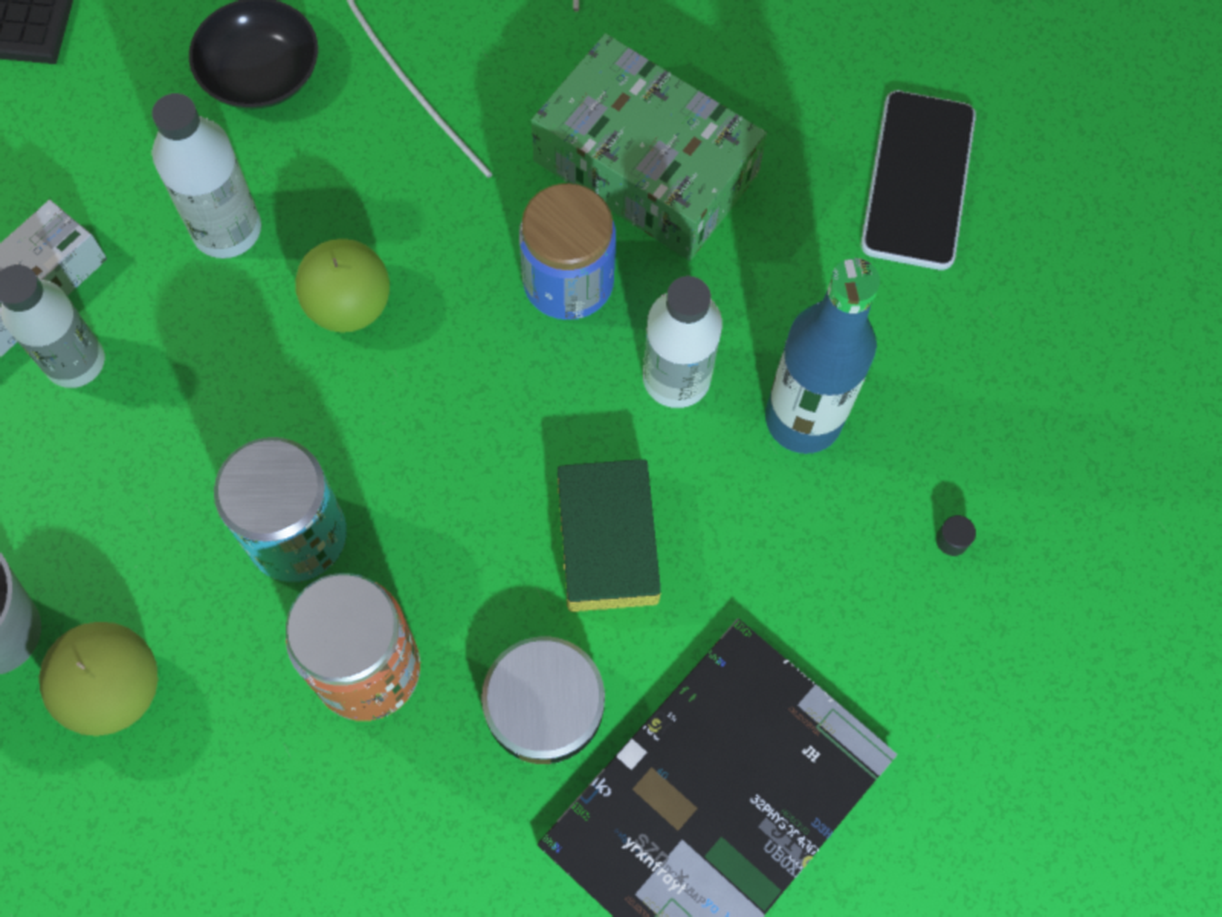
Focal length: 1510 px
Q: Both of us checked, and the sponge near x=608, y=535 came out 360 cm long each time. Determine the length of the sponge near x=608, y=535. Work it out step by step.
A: 360 cm can't be right, so I'll go by the picture.
Depth ~ 108.9 cm
Edge pixels: (603, 461), (615, 608)
Size in pixels = sqrt((615 - 603)**2 + (608 - 461)**2) = 147 px
Actual size = depth * size in pixels / focal length = 108.9 * 147 / 1510 = 10.6 cm
